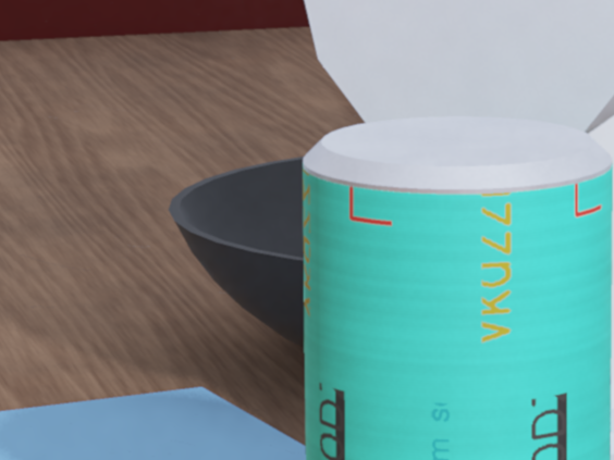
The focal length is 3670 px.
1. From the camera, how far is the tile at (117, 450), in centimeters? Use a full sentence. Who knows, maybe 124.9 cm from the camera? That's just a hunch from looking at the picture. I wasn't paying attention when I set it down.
The depth of the tile at (117, 450) is 97.7 centimeters.
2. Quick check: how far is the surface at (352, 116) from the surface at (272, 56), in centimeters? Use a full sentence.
As the crow flies, the surface at (352, 116) to the surface at (272, 56) is 16 centimeters.
